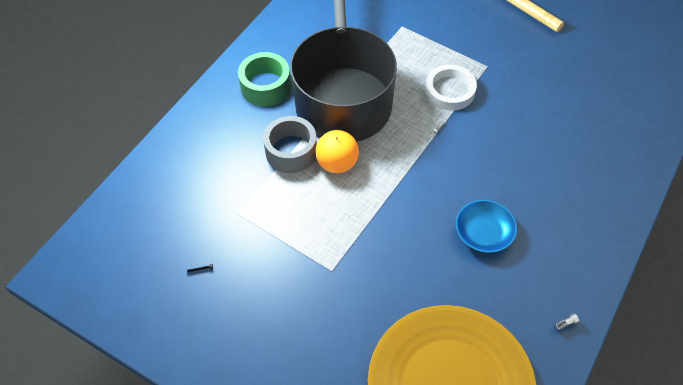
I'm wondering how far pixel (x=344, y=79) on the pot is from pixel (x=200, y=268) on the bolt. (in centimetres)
49.8cm.
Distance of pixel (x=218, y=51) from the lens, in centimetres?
238.5cm.
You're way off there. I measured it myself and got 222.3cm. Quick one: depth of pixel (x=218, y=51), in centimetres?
222.3cm.
